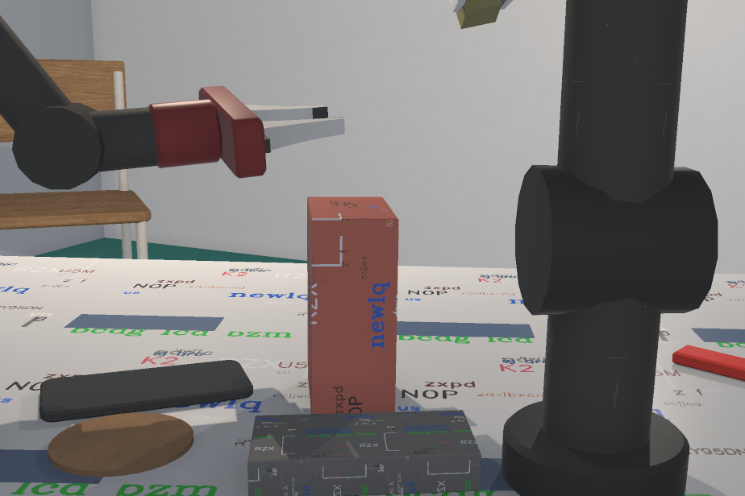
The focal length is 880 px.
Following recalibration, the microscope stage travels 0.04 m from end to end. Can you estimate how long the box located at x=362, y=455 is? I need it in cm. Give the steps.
Distance from the camera ≈ 55.2 cm
Opposite edges: (248, 458), (478, 448)
Apparent size = sqrt((478 - 248)^2 + (458 - 448)^2) = 230 px
Physical size = distance from the camera * apparent size / focal length = 55.2 * 230 / 880 = 14.4 cm
